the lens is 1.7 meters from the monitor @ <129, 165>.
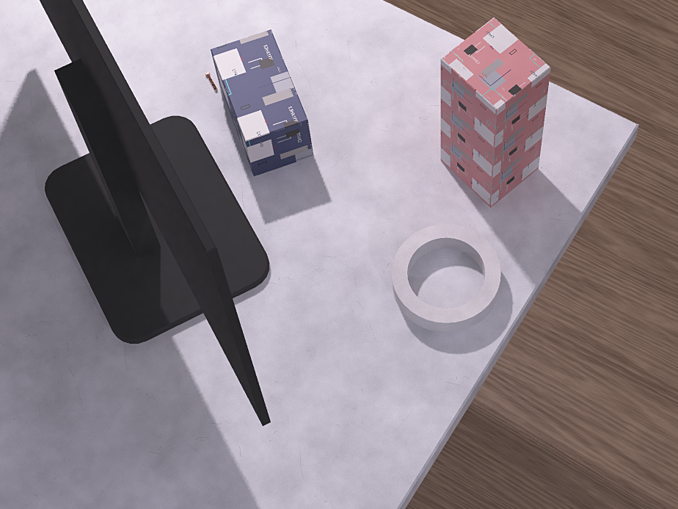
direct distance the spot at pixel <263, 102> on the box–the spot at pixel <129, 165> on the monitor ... 0.2 meters.
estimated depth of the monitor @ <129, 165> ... 1.7 meters.
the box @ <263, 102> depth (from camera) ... 1.8 meters.
